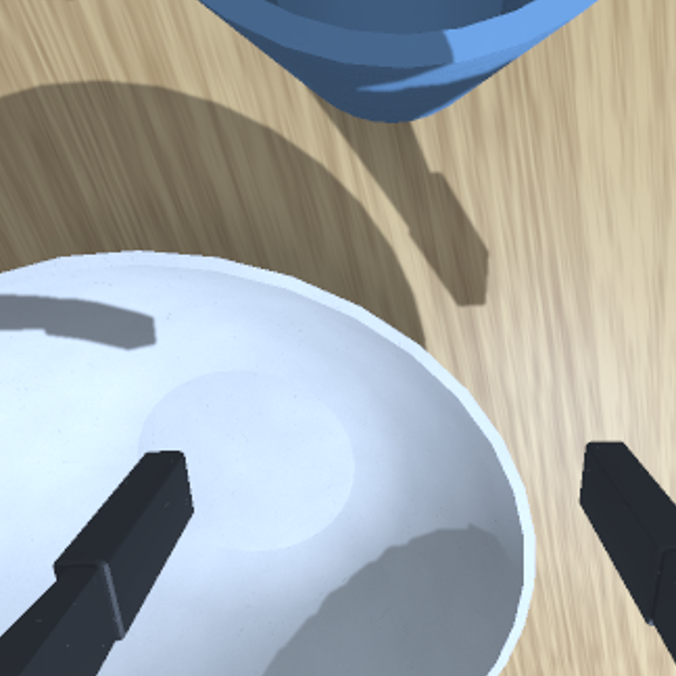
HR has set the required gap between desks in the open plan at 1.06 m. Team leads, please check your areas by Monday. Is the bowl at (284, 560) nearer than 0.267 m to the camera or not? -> Yes.
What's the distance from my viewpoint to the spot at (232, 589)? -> Approximately 0.204 m.
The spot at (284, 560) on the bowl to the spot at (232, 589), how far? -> Approximately 0.023 m.
